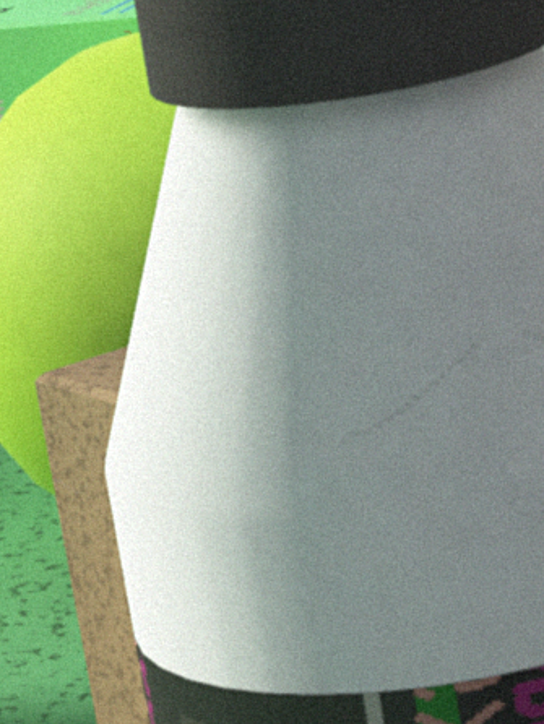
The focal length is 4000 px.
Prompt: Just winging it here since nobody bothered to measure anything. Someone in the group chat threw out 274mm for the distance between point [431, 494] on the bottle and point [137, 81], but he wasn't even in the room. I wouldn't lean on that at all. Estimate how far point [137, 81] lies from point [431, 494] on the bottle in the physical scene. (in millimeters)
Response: 286mm.

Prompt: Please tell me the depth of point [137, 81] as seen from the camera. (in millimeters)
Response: 550mm.

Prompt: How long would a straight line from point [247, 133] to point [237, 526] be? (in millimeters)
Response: 27mm.

